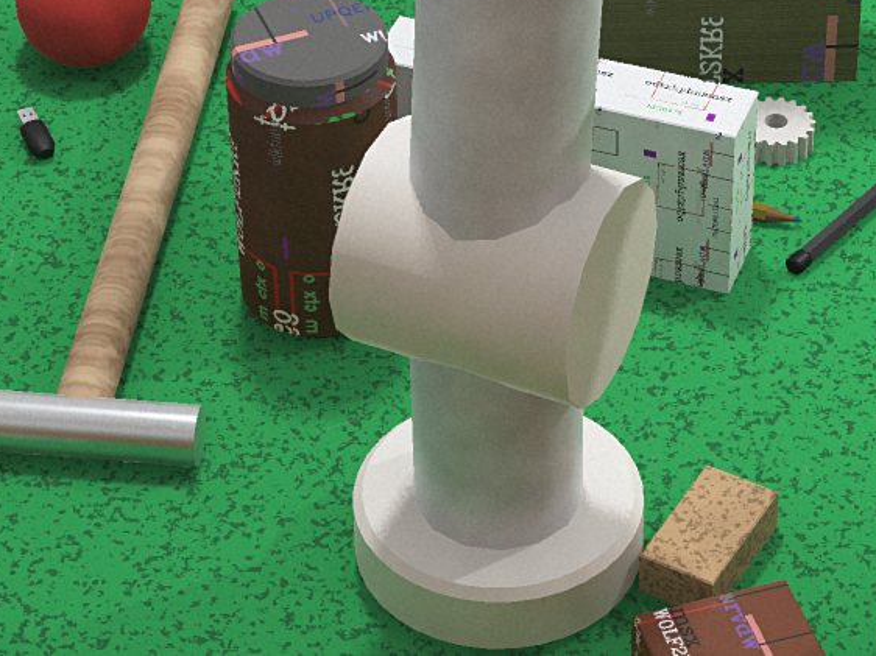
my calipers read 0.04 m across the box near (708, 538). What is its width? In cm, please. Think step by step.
Real span = 4.0 cm (given)
Answer: 4.0 cm
